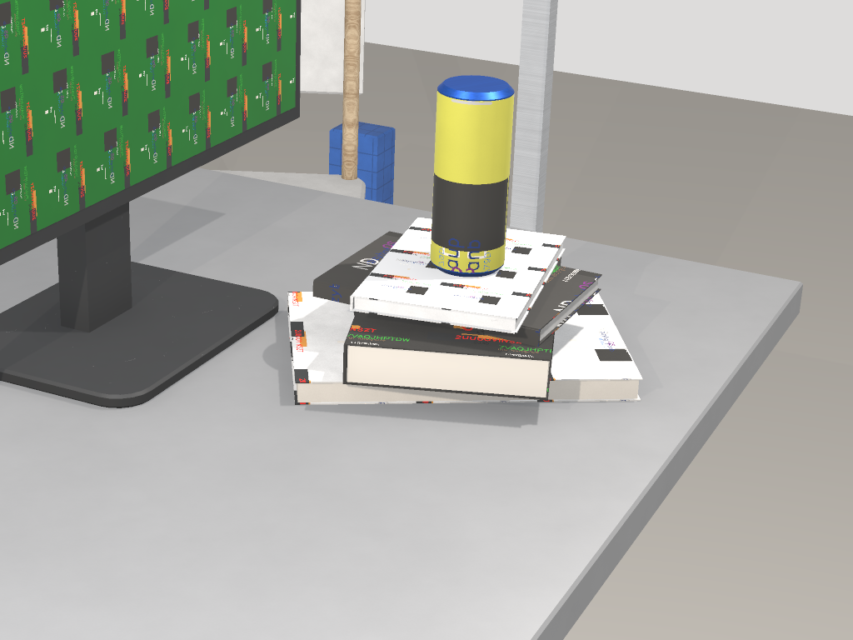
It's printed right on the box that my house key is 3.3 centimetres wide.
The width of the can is 5.2 centimetres.
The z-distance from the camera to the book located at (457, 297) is 119.7 centimetres.
